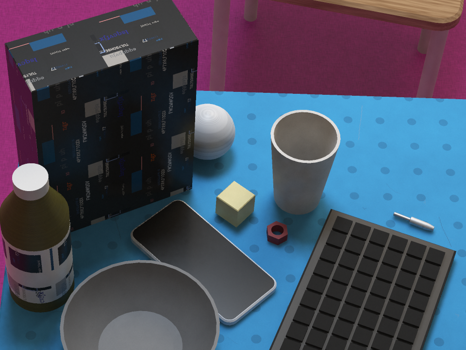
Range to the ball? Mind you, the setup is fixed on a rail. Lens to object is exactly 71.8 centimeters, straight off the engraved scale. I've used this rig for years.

71.8 centimeters.

